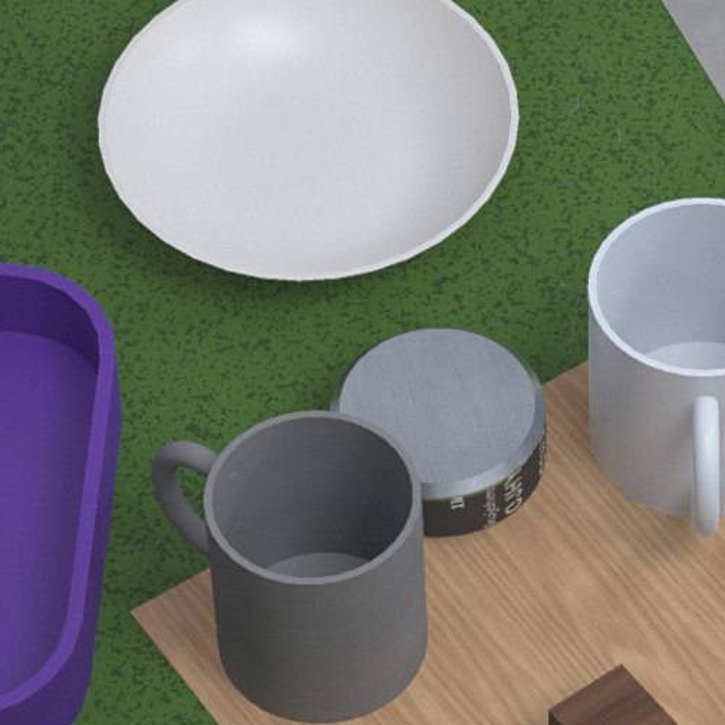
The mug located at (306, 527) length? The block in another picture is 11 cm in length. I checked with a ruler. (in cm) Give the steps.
Distance from the camera ≈ 204.2 cm
Edge pixels: (270, 419), (345, 720)
Size in the image = sqrt((345 - 270)^2 + (720 - 419)^2) = 310 px
Focal length ≈ 5370 px
True size = distance from the camera * size in the image / focal length = 204.2 * 310 / 5370 = 11.8 cm
